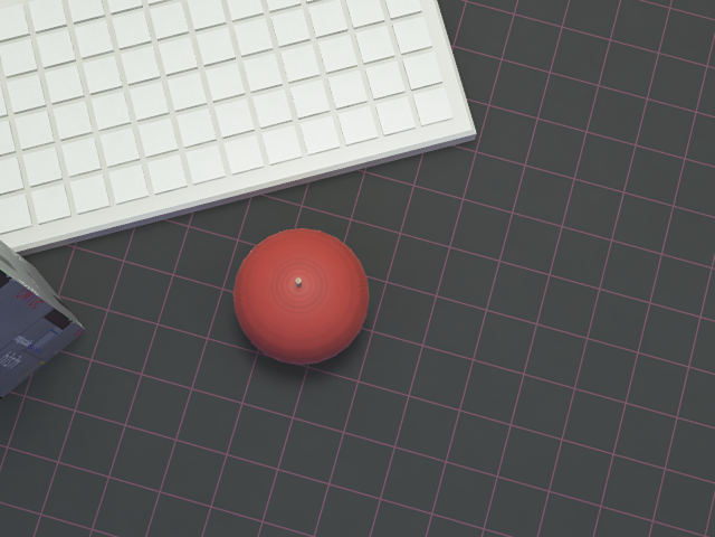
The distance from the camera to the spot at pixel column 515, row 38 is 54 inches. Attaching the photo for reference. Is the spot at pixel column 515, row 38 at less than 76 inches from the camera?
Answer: Yep
